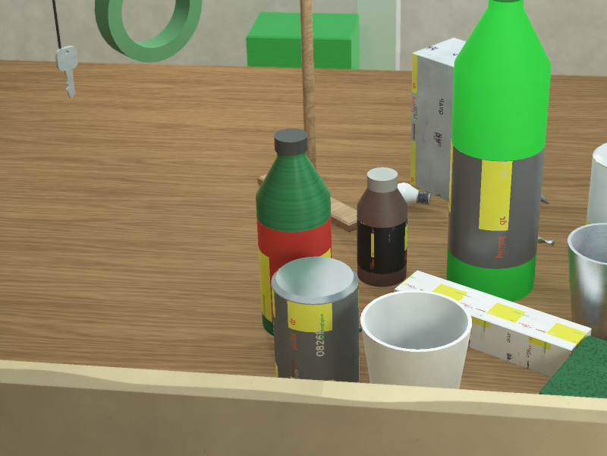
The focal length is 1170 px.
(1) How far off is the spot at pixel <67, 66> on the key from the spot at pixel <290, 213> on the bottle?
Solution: 9.6 in
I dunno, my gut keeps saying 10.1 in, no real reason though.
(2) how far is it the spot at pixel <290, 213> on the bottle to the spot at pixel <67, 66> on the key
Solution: 9.6 in
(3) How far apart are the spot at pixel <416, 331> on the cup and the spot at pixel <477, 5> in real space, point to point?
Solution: 110.5 in
